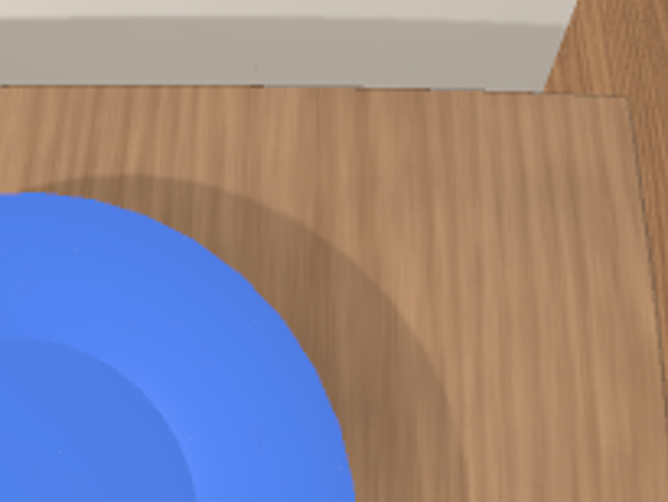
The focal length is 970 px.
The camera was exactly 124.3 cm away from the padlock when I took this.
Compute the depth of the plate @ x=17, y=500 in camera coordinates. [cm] approximately 26.7 centimeters
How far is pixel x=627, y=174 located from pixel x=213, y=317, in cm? approximately 14.6 centimeters
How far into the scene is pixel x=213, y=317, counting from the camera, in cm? approximately 28.2 centimeters
